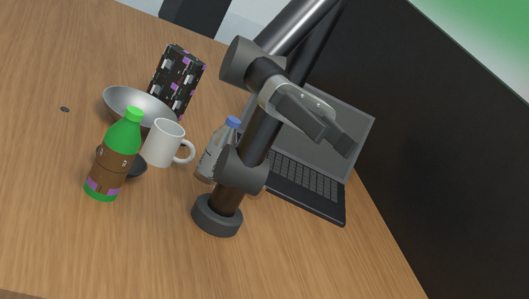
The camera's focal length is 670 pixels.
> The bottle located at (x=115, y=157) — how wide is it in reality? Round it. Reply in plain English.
2 inches wide.
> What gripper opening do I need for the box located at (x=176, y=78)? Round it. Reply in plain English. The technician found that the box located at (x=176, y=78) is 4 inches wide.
4 inches, going by the figure you gave.
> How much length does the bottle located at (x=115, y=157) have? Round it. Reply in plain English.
7 inches end to end.
